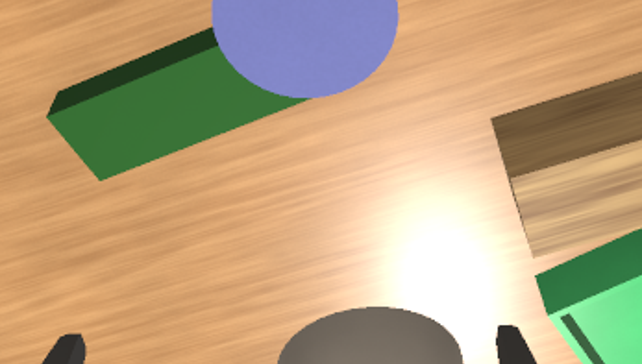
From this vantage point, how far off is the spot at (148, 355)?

0.363 metres

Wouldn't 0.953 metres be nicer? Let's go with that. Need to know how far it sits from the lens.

0.363 metres

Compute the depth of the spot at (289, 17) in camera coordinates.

0.126 metres

